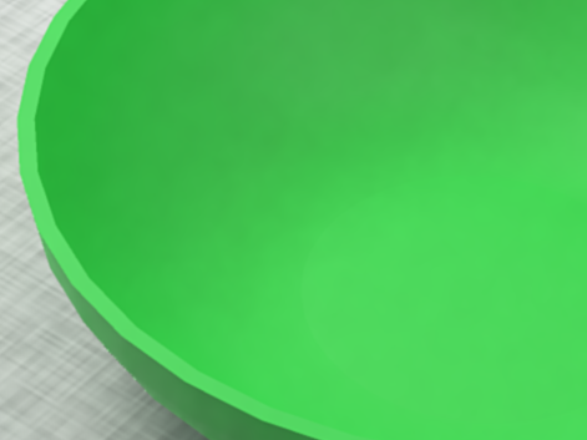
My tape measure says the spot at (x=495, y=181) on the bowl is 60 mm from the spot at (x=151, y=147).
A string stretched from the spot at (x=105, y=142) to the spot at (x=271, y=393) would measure 51 mm.
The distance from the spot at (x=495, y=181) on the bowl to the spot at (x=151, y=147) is 60 mm.
